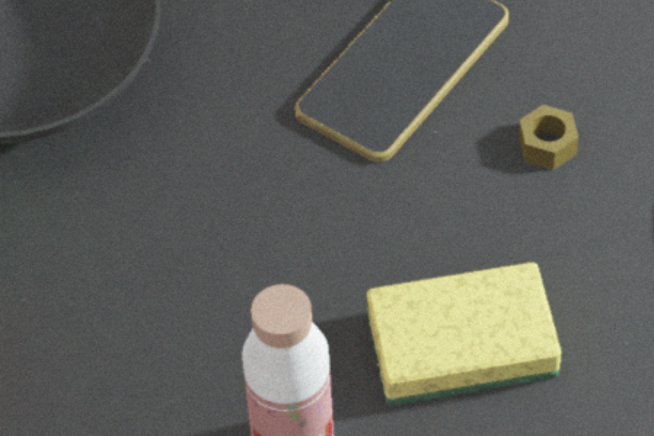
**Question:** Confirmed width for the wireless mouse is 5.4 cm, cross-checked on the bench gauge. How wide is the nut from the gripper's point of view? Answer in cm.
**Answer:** 3.5 cm

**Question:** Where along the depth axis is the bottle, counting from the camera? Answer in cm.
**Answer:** 119.5 cm

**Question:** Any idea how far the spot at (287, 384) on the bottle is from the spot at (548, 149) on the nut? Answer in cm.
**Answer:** 26.9 cm

